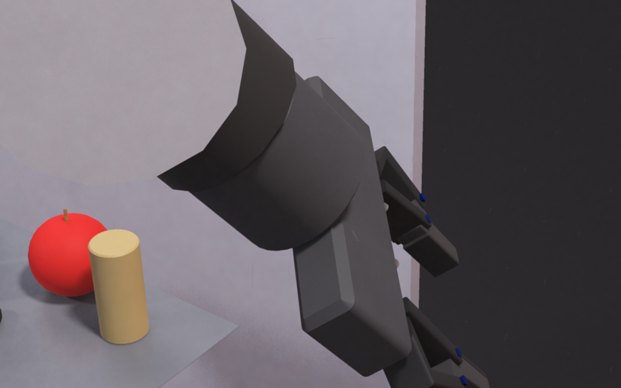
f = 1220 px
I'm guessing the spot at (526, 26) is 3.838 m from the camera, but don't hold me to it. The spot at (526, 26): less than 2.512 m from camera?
No.

